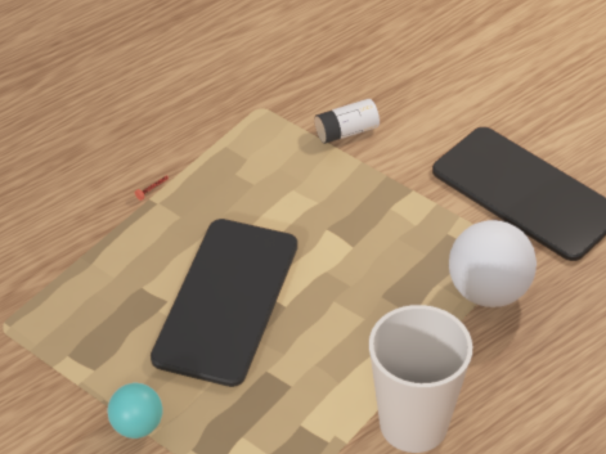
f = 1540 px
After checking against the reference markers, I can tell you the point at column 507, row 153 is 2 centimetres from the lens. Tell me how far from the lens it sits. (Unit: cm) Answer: That 2 centimetres doesn't fit this picture. I'd estimate 130.4 centimetres.
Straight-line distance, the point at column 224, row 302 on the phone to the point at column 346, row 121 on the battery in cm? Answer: 21.2 centimetres.
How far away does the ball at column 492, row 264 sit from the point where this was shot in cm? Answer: 115.5 centimetres.
